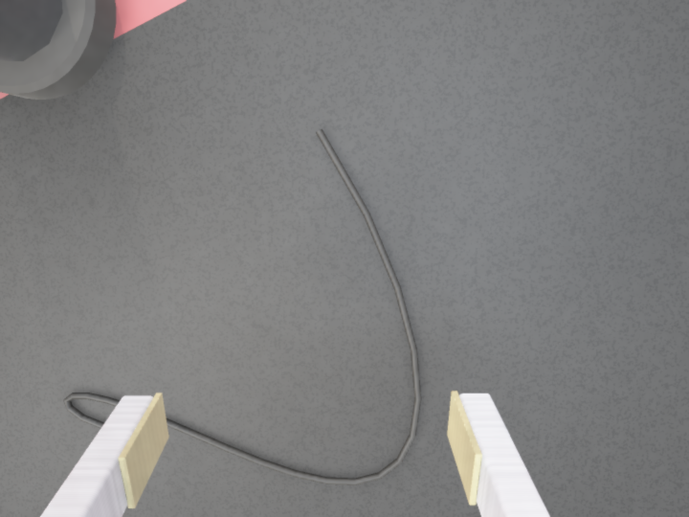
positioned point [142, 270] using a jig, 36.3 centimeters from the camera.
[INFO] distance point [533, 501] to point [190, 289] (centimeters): 27.9
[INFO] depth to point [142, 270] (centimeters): 36.3
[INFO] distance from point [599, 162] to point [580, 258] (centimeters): 6.8
